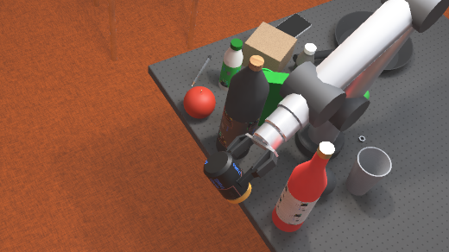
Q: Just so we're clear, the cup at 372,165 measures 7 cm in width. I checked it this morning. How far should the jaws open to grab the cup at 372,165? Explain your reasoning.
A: Real span = 7.0 cm (your figure)
Answer: 7.0 cm
